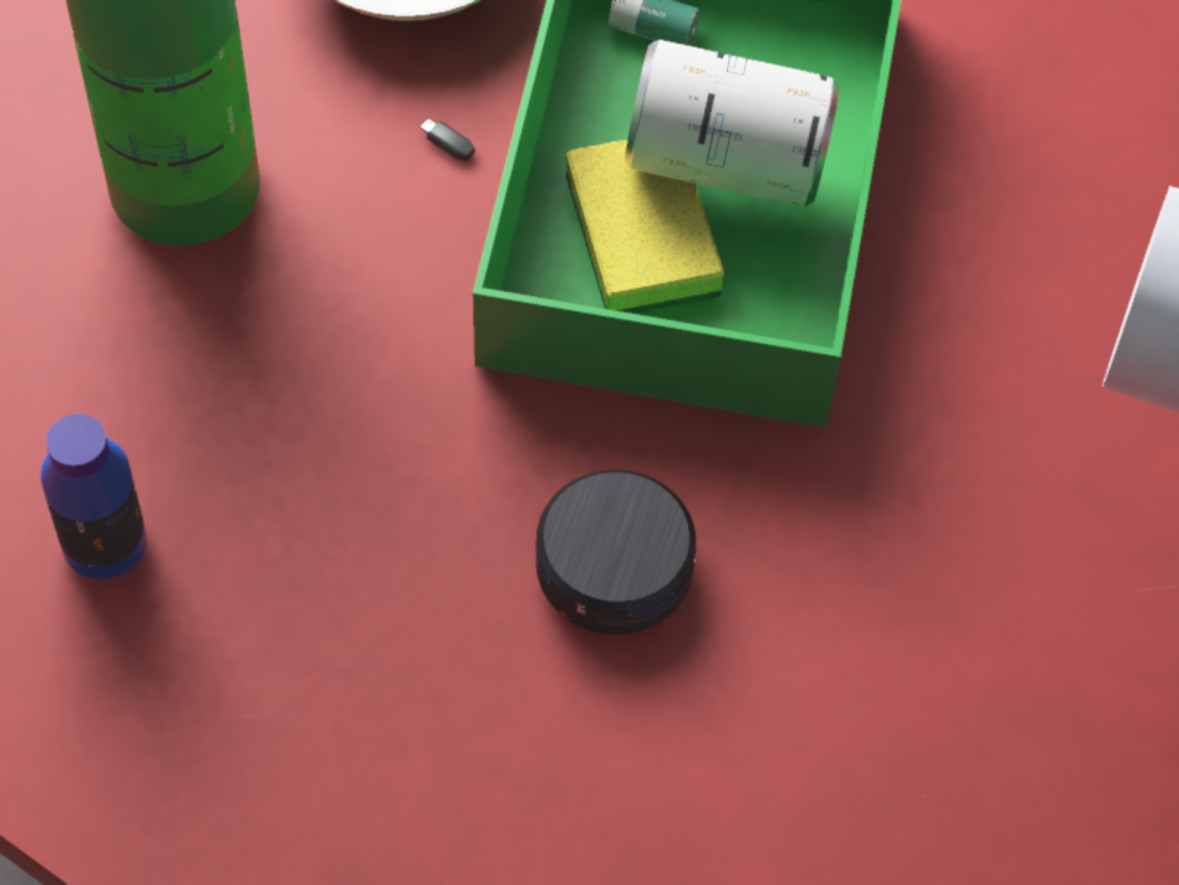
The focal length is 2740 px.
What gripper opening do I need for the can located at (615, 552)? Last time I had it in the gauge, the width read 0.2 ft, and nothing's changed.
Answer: 0.2 ft
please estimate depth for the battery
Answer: 3.9 ft
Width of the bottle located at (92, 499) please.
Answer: 0.1 ft
